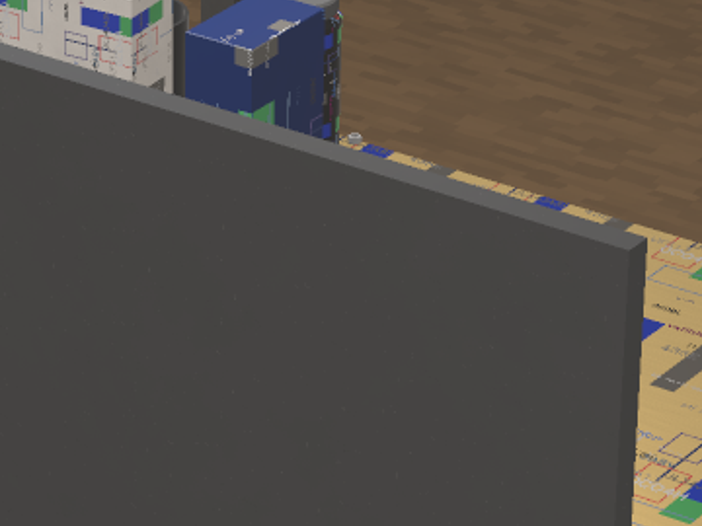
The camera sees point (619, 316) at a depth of 2.45 metres.
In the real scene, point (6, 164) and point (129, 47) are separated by 0.41 metres, point to point.
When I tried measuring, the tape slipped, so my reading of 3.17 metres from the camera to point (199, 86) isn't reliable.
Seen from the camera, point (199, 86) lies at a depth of 3.31 metres.
